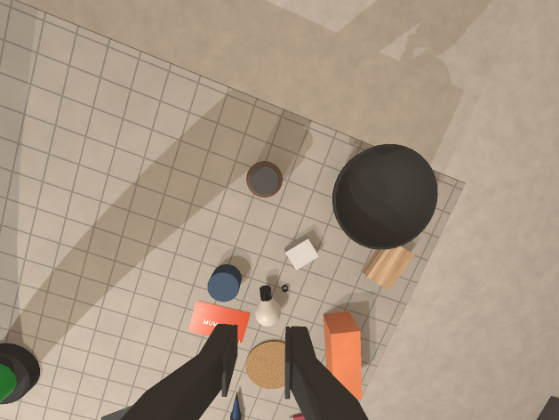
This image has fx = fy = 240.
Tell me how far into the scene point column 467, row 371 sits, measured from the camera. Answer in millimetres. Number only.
1149
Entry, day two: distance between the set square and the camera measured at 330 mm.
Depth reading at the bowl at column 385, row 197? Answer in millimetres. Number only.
357
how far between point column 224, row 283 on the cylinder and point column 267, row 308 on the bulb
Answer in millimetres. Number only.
70
